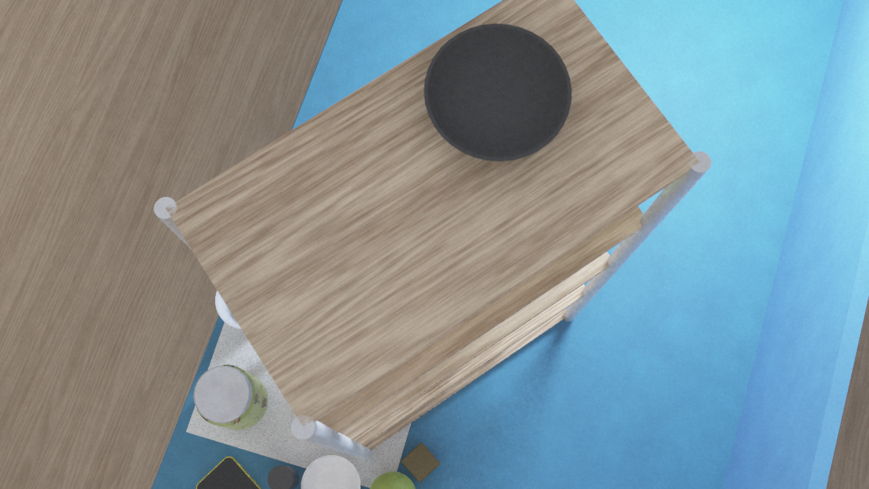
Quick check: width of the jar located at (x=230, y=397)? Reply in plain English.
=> It's about 0.083 m across.
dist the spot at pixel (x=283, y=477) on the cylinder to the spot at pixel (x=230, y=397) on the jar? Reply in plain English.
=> Straight line: 0.145 m.
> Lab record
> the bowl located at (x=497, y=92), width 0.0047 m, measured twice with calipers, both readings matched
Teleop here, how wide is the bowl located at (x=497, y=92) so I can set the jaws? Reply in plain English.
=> I think there's been a mix-up: it looks like 0.116 m, not 0.0047 m.
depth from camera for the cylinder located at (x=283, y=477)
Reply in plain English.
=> Roughly 1.351 m.
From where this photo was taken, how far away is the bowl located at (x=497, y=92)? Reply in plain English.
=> Its depth is about 0.77 m.
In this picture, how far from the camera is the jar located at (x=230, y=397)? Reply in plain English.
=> 1.309 m or so.
